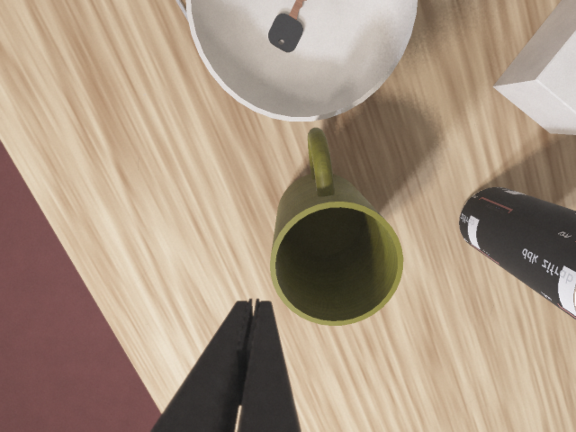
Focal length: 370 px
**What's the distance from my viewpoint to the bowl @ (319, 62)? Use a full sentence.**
The bowl @ (319, 62) has a depth from the camera of 26.7 centimeters.

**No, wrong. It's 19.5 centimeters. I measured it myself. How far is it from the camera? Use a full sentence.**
The distance from the camera to the bowl @ (319, 62) is 19.5 centimeters.

